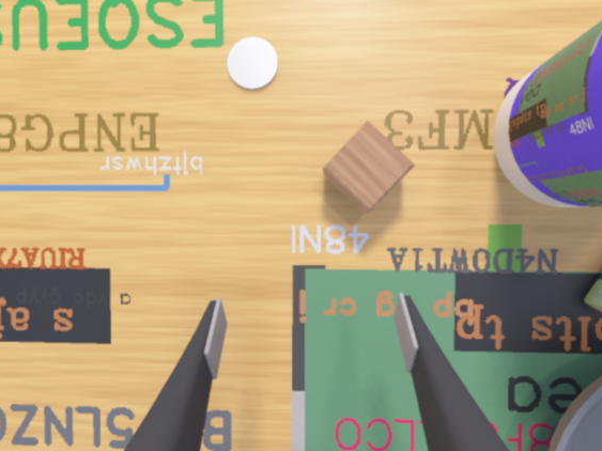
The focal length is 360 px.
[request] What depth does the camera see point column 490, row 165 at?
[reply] 172mm.
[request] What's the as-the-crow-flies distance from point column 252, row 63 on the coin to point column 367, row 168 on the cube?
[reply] 81mm.
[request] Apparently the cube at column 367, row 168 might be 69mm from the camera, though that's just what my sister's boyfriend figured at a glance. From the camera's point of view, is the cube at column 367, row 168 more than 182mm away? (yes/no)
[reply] No.
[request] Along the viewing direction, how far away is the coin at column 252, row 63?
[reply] 179mm.
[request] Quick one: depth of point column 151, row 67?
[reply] 186mm.
